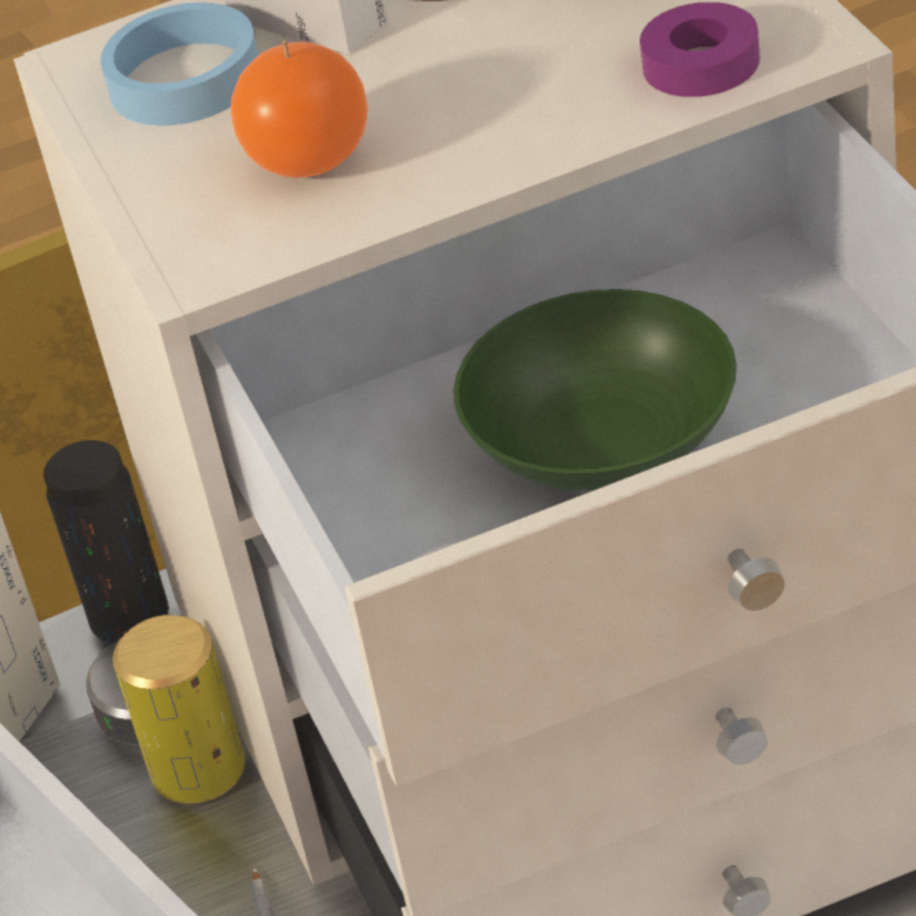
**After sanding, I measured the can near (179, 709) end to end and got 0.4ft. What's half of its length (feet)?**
That comes to 0.2ft.

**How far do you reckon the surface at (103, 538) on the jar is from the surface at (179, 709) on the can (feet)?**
It comes to 0.5ft.

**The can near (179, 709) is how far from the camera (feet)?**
The depth is 5.2ft.

